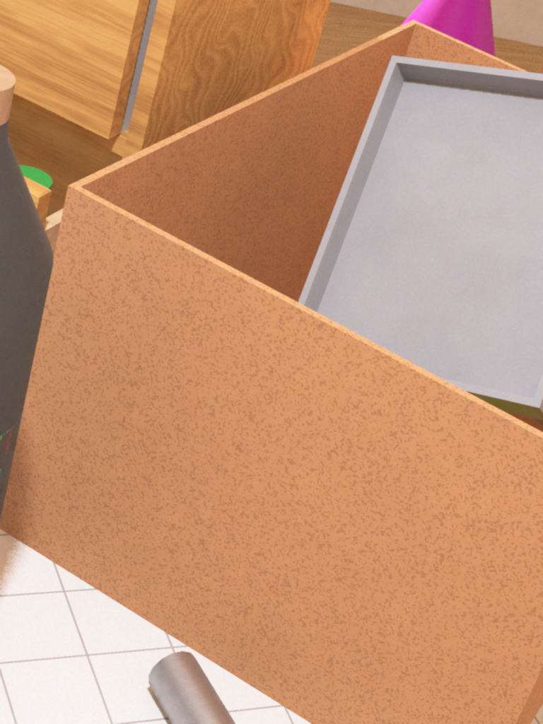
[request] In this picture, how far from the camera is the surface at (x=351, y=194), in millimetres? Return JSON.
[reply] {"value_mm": 819}
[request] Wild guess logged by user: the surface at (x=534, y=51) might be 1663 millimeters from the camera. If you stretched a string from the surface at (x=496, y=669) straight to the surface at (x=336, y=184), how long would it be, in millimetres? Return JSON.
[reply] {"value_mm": 440}
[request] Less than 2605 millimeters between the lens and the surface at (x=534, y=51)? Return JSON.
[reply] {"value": false}
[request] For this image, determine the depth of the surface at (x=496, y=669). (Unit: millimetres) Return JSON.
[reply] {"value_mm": 731}
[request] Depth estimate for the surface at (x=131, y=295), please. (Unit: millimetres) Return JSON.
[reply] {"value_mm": 755}
